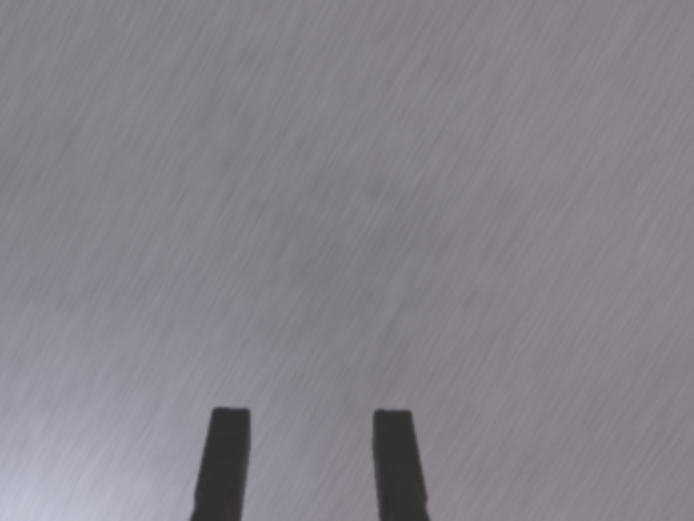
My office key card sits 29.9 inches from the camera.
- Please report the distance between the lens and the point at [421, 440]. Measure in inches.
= 12.1
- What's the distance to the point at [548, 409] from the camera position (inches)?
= 12
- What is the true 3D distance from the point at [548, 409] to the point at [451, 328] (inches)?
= 1.7
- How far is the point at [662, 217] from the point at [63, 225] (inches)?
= 8
